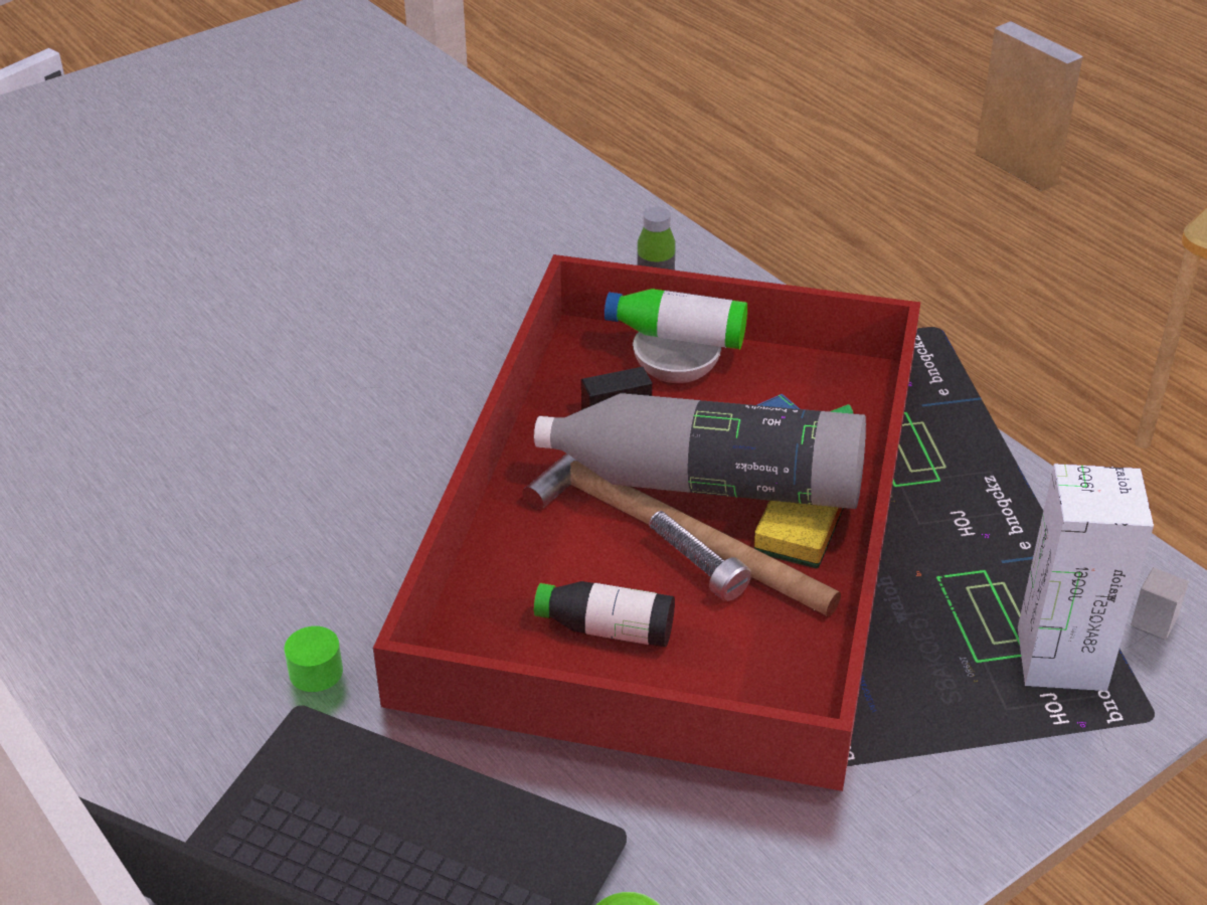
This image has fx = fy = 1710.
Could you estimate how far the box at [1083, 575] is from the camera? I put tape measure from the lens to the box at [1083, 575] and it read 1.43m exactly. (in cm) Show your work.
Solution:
Distance from the camera = 143.0 cm (given)
No estimate is needed, so the answer is 143.0 cm.
